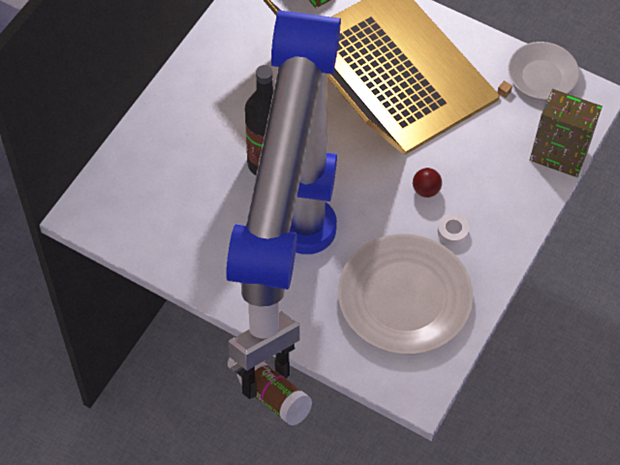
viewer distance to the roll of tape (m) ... 2.8
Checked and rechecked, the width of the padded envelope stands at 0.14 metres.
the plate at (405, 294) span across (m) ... 0.25
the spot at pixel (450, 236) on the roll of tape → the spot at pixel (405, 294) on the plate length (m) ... 0.15
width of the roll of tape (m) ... 0.06
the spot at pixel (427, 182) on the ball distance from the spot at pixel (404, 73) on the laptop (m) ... 0.29
